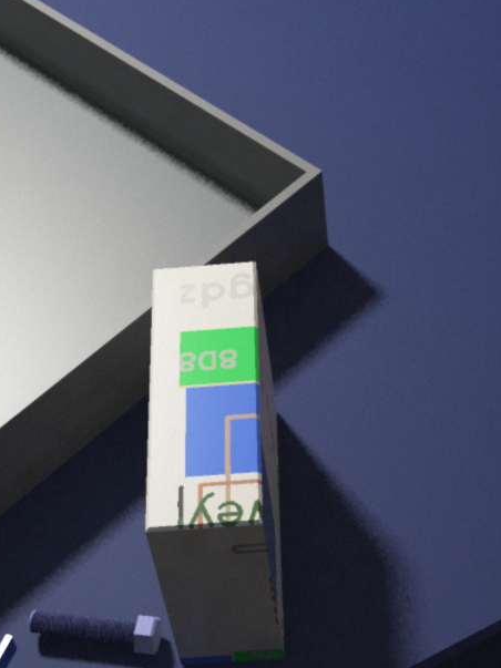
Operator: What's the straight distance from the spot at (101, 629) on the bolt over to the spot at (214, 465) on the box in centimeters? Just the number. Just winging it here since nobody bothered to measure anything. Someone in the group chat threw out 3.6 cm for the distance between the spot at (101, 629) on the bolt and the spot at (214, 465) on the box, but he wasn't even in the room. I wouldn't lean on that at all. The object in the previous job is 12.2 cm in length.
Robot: 6.7
